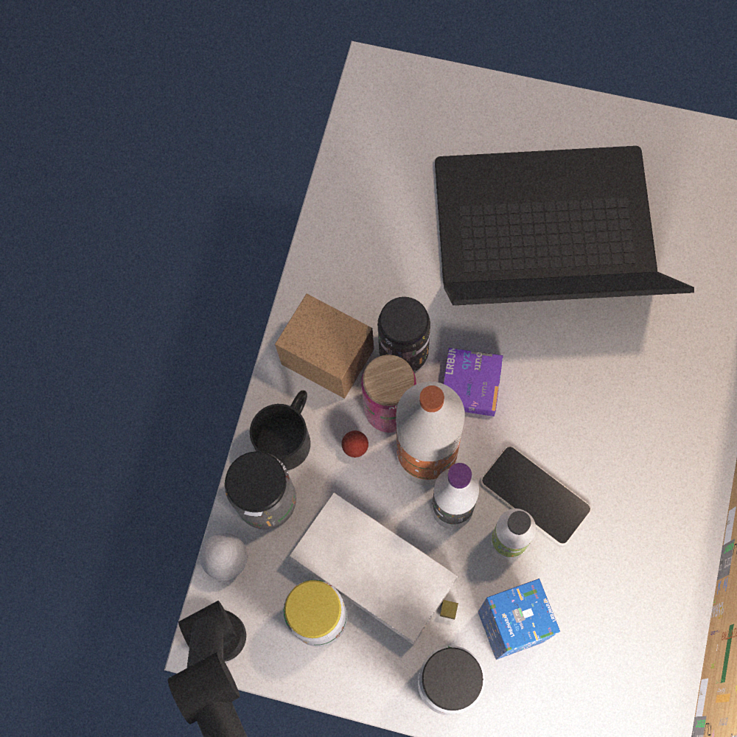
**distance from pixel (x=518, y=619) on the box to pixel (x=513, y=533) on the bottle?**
Just about 0.12 m.

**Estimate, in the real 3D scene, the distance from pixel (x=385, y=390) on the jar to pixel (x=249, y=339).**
About 1.08 m.

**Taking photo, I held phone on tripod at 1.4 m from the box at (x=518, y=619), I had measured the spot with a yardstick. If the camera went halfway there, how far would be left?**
That would be 0.7 m.

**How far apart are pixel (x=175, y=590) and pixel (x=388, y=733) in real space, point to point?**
Straight line: 0.52 m.

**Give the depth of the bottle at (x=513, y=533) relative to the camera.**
Depth: 1.47 m.

